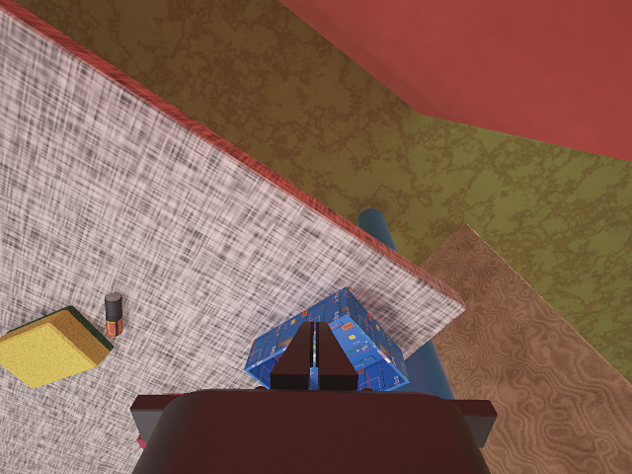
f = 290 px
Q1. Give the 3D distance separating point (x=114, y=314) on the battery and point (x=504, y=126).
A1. 51.3 centimeters

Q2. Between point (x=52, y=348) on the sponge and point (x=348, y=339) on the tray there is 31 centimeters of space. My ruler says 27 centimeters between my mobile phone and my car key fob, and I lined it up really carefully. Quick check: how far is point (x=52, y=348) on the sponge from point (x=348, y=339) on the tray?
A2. 31 centimeters

